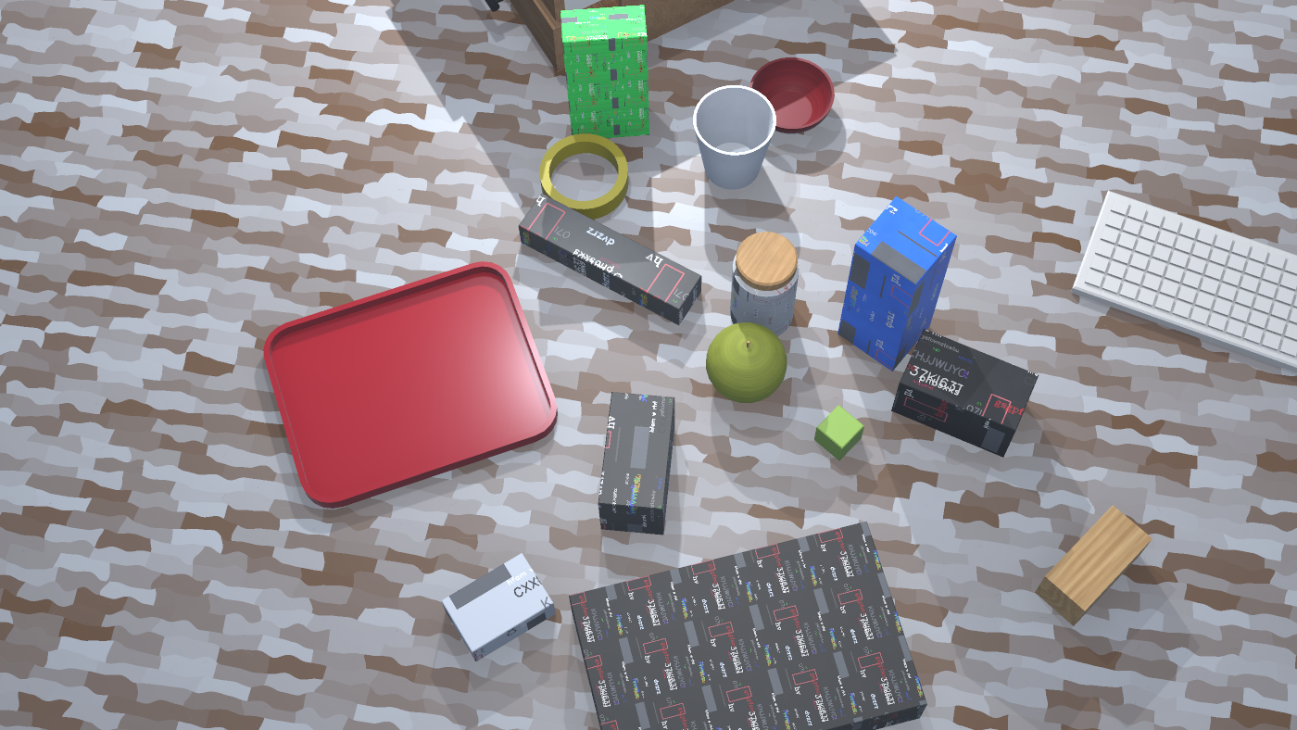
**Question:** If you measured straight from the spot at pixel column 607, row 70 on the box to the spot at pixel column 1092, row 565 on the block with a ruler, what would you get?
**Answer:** 0.7 meters.

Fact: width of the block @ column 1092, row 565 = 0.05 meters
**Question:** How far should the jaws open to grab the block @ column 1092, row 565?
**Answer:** 0.05 meters.

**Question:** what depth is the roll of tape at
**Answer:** 1.89 meters.

